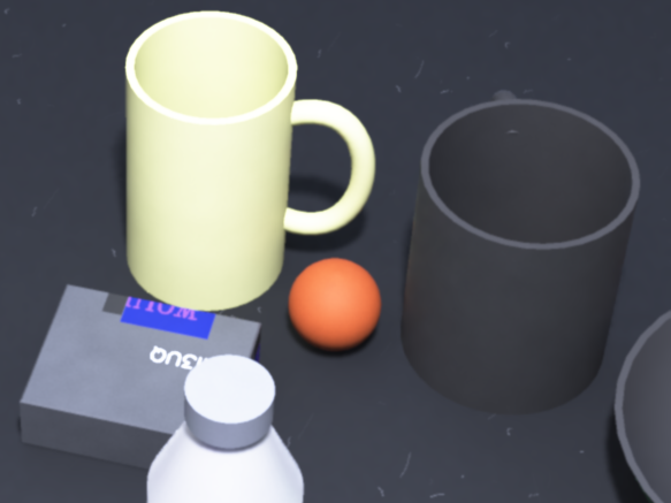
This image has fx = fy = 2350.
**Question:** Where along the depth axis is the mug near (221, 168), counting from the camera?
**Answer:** About 97.7 cm.

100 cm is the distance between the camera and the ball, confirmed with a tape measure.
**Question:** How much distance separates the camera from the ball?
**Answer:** 100 cm.

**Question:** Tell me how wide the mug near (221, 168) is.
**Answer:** About 10.6 cm.

